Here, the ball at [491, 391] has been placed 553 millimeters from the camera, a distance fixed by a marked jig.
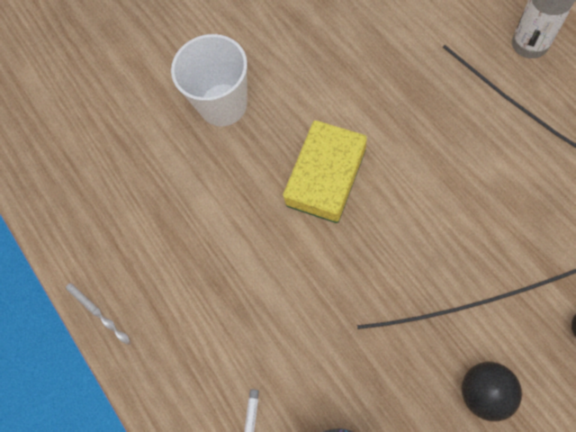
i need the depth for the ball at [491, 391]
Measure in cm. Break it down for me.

Distance from the camera ≈ 55.3 cm, as given
There's nothing to calculate: the depth is 55.3 cm.
